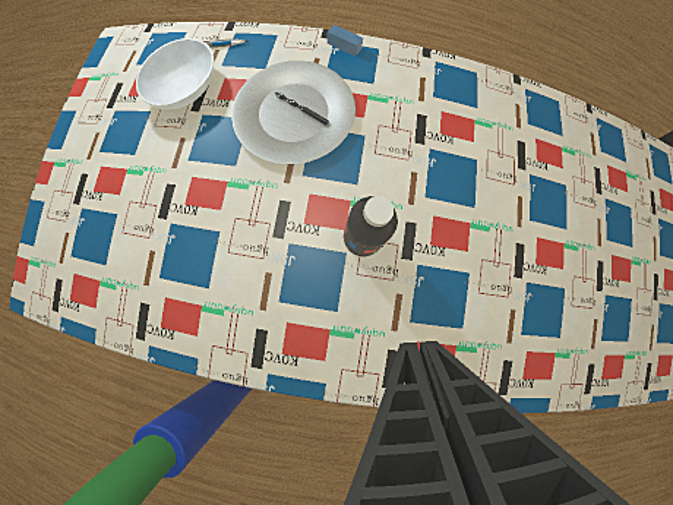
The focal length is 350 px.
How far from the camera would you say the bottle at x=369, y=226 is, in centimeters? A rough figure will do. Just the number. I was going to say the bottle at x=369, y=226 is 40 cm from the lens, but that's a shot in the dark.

37

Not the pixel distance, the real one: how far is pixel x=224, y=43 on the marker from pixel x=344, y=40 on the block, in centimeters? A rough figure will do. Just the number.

21

